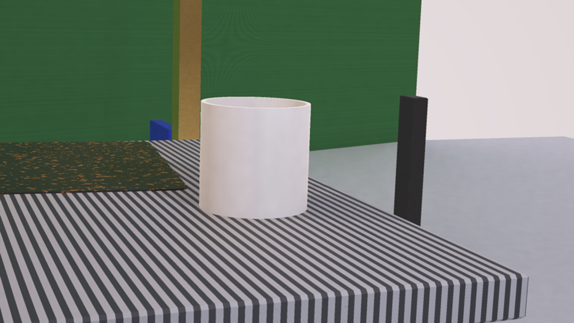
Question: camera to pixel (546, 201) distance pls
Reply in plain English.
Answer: I'd estimate 4.232 m.

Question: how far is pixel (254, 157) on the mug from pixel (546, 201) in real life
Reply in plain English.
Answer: They're about 3.816 m apart.

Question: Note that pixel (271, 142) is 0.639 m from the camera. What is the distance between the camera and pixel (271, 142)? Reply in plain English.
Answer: 0.639 m, as you mentioned.

